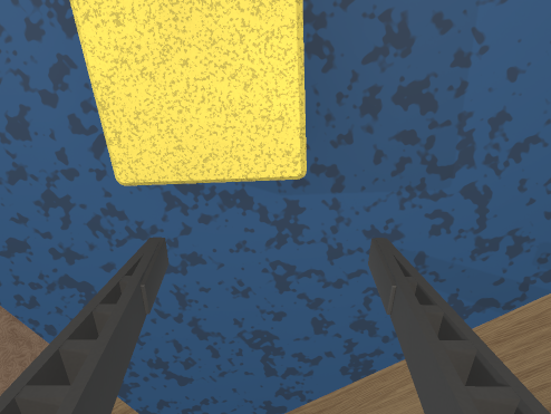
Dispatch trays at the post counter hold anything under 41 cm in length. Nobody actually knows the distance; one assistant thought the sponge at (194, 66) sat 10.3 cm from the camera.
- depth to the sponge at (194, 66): 13.2 cm
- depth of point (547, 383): 104.6 cm
